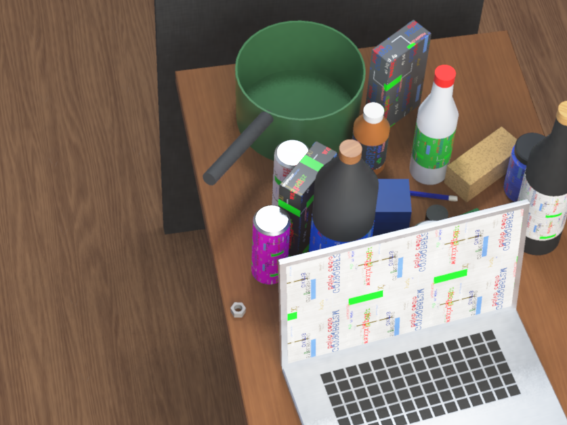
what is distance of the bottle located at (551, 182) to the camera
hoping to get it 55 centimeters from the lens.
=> 240 centimeters
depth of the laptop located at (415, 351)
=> 242 centimeters
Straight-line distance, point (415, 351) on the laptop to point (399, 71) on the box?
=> 44 centimeters
